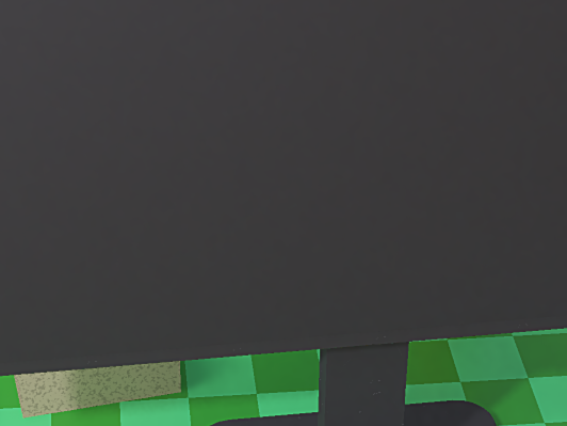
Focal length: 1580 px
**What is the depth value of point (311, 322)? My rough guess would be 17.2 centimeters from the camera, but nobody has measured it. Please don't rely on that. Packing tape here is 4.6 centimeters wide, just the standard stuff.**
101.9 centimeters

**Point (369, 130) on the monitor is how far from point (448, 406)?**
31.6 centimeters

